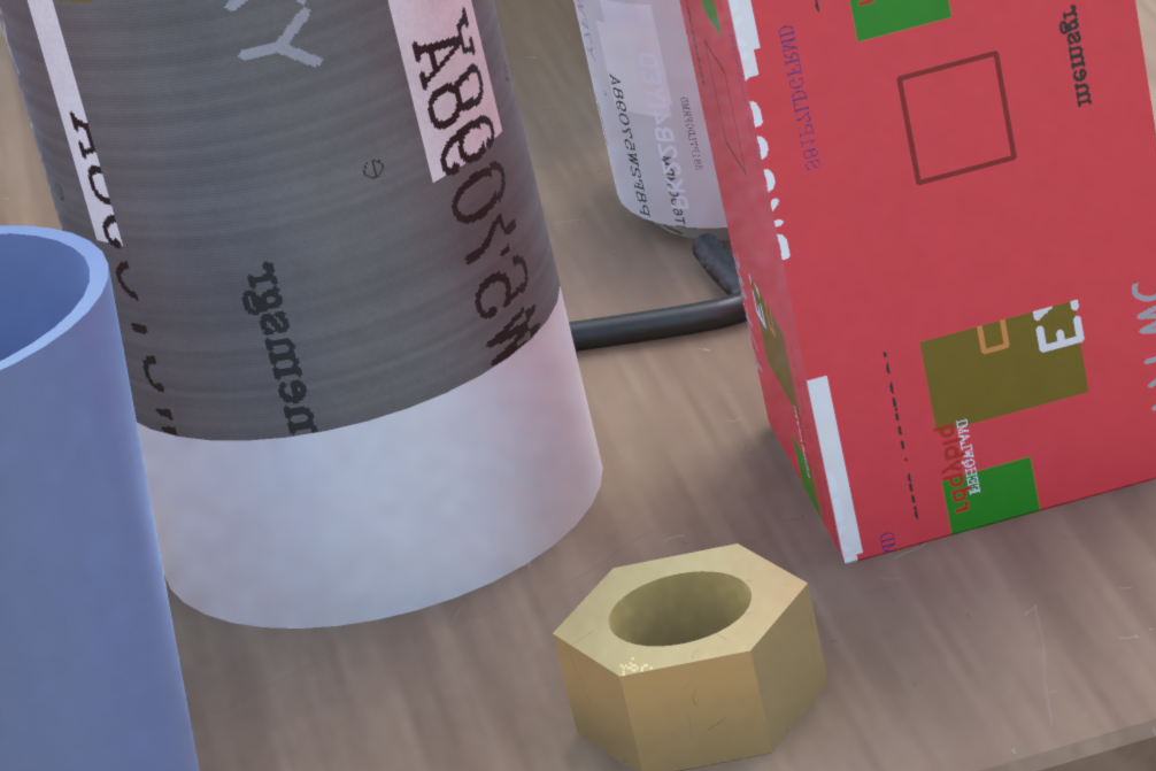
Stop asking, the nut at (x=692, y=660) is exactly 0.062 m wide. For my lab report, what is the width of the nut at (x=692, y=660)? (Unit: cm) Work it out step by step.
True size ≈ 6.2 cm (your figure)
There's nothing to calculate: the width is 6.2 cm.
